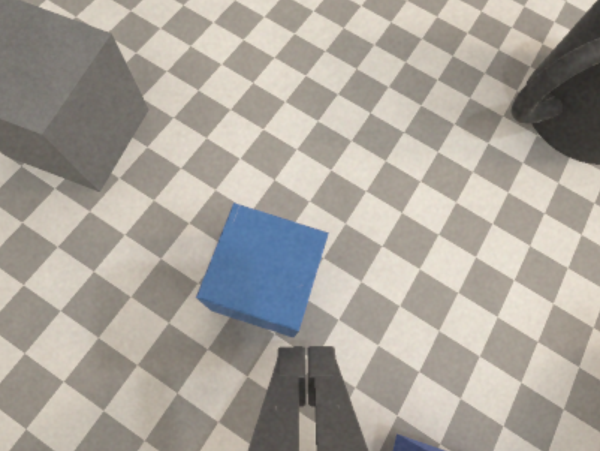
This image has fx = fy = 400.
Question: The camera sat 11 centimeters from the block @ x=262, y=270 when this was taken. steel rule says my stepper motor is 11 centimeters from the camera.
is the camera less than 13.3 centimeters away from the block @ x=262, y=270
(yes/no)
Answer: Yes

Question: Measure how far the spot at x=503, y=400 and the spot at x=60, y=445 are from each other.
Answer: 14 centimeters

